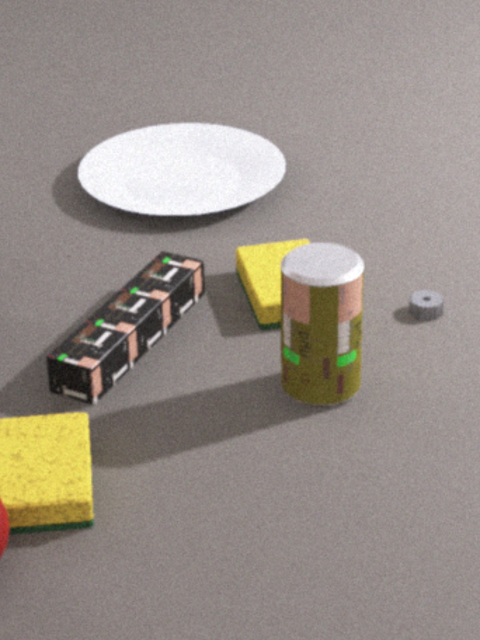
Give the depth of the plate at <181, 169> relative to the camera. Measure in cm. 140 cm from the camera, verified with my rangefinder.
In camera coordinates, the plate at <181, 169> has a depth of 140 cm.

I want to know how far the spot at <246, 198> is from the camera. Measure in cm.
The distance between the lens and the spot at <246, 198> is 132.2 cm.

